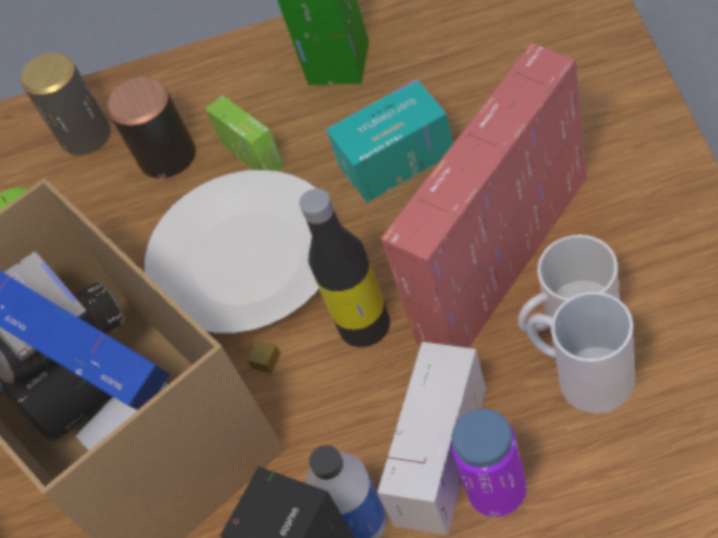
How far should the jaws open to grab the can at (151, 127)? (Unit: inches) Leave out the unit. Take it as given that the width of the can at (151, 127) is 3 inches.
3

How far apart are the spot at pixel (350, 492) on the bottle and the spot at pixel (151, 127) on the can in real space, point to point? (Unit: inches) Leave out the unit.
24

